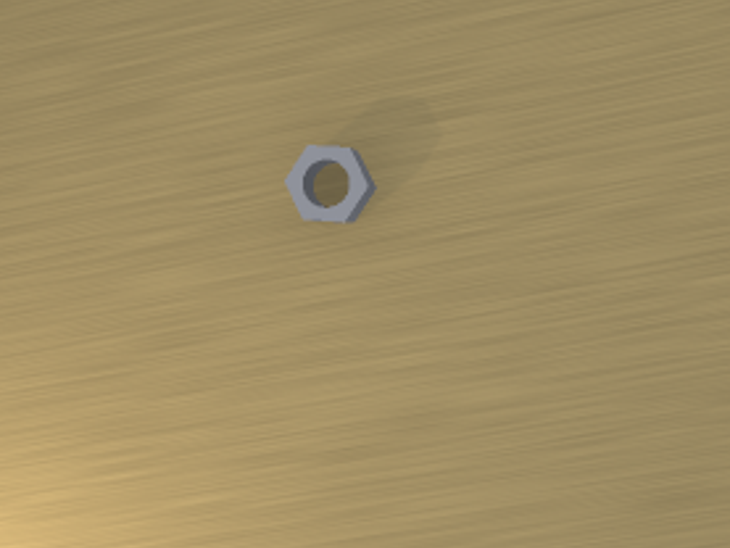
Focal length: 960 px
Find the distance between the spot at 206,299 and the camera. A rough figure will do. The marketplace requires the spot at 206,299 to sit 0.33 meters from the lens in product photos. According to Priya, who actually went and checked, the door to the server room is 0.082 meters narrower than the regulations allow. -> The z-distance from the camera to the spot at 206,299 is 0.27 meters.
